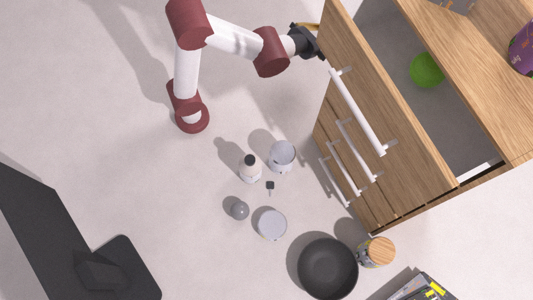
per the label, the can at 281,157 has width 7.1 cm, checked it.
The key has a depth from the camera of 129.5 cm.
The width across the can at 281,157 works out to 7.1 cm.
